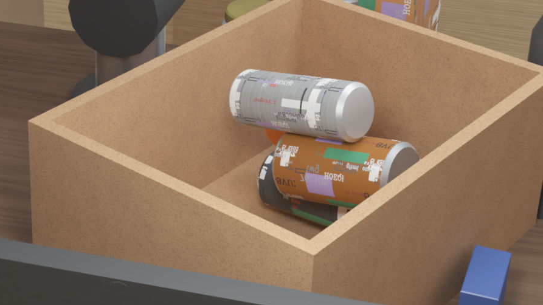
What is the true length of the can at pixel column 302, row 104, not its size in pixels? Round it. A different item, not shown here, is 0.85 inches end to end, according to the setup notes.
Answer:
Roughly 5 inches.
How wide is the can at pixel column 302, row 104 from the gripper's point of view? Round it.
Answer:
I'd say 2 inches.
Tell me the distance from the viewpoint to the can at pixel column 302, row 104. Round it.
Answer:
About 45 inches.
